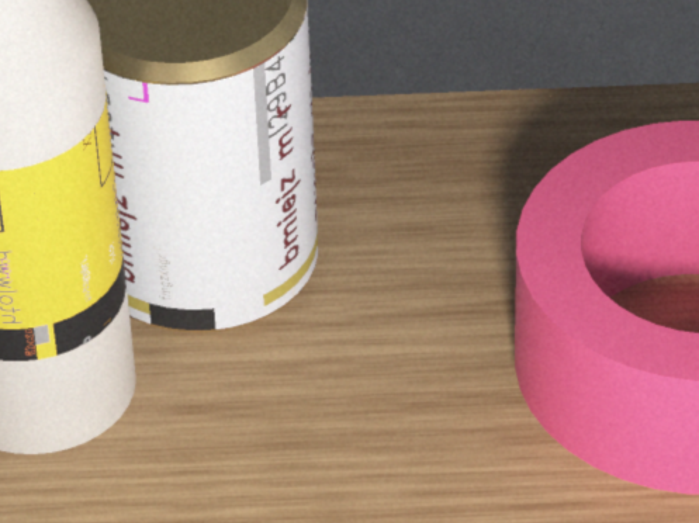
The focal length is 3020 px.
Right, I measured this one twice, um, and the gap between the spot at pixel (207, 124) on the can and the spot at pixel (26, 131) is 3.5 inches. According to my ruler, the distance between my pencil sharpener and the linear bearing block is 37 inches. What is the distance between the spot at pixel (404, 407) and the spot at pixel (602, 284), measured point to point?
3.6 inches

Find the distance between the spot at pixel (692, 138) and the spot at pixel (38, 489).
10.6 inches

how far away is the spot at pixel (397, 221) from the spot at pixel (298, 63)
4.7 inches

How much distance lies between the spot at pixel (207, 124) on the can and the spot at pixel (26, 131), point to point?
3.5 inches

